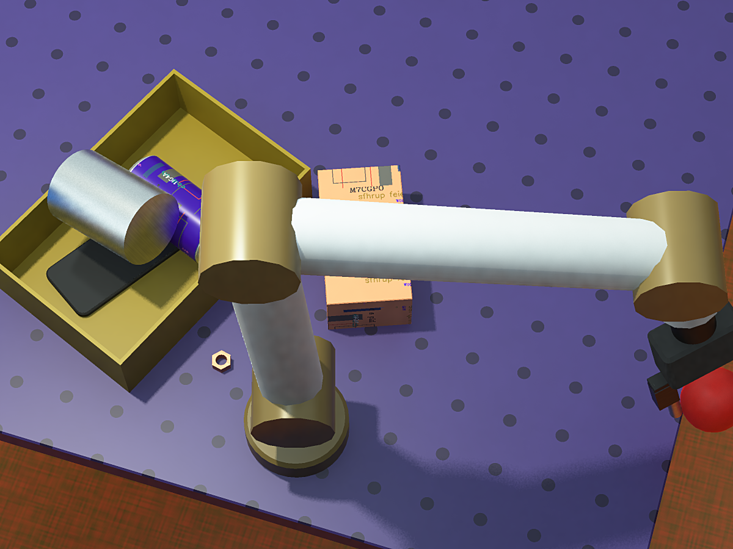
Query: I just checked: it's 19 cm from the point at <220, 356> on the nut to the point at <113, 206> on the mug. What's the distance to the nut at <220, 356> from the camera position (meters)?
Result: 1.75 metres
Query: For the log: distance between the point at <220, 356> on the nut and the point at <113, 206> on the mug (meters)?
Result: 0.19 metres
